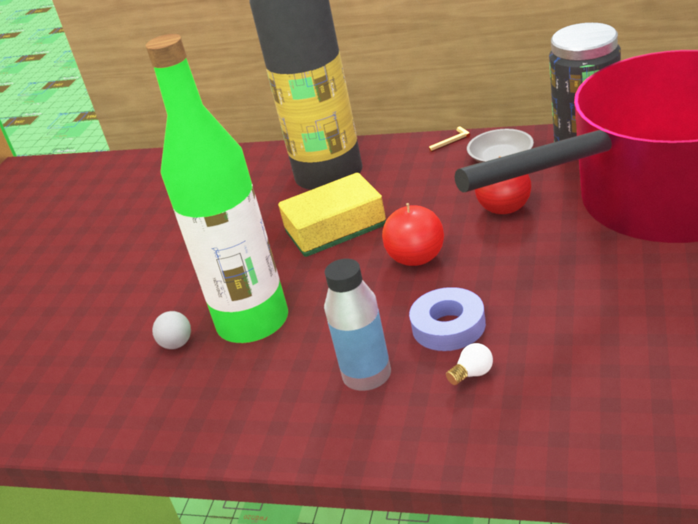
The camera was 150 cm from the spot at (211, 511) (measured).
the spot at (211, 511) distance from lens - 150 cm
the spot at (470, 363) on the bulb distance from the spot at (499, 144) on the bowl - 32.4 cm
